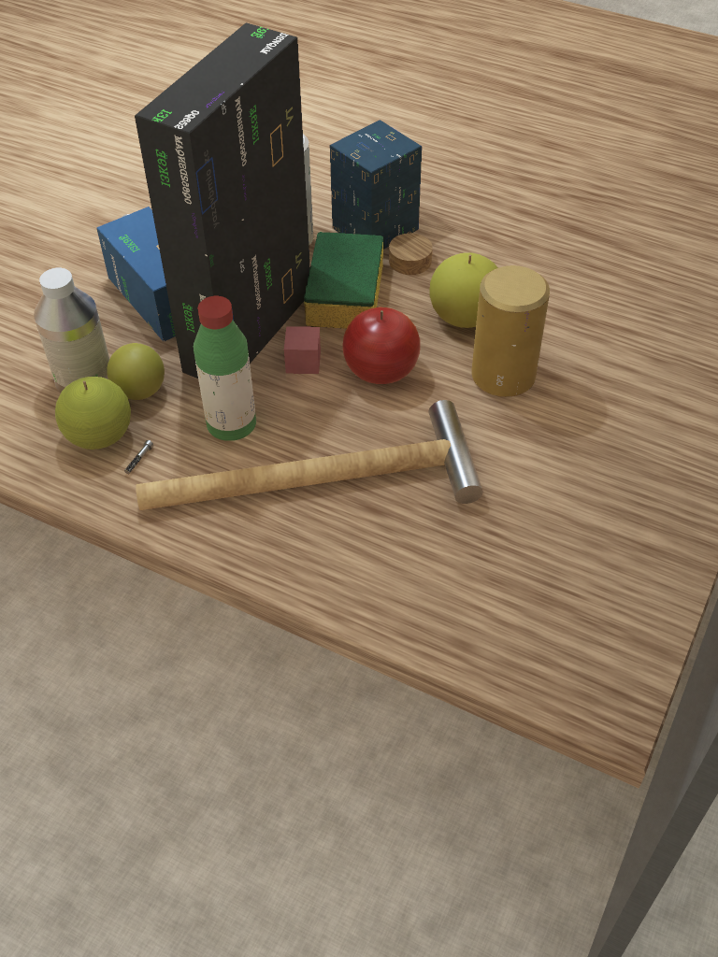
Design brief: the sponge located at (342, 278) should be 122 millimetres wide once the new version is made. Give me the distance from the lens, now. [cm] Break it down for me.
Actual size ~ 7.6 cm
Endpoints: (308, 277), (379, 284)
Size in the image = sqrt((379 - 308)**2 + (284 - 277)**2) = 71 px
Focal length ~ 1100 px
Depth = focal length * actual size / size in the image = 1100 * 7.6 / 71 = 117.7 cm
